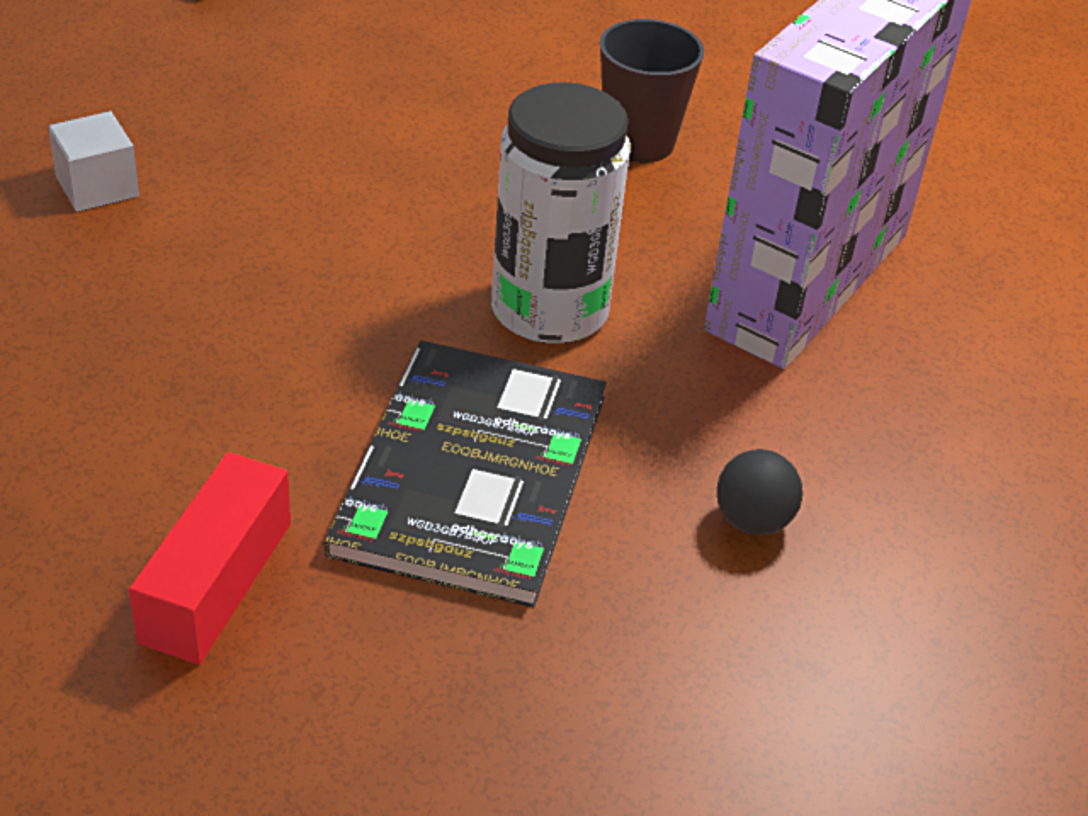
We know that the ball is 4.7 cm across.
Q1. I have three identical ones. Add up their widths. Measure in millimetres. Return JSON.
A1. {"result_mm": 141}

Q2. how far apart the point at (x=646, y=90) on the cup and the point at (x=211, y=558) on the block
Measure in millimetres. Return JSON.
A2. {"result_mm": 490}

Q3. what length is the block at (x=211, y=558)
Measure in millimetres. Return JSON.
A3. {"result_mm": 115}

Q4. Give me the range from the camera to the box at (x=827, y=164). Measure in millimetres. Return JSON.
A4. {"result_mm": 940}

